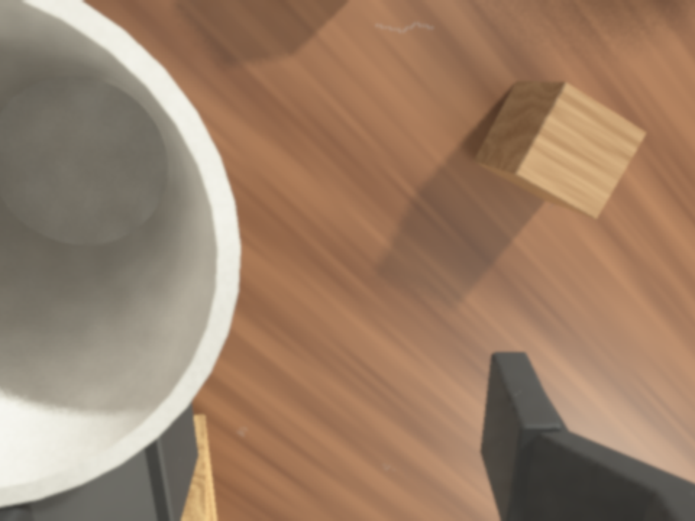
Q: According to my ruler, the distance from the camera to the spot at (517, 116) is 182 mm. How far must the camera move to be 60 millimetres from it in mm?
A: 122 millimetres
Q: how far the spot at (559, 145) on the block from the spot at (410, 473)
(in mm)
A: 122 millimetres
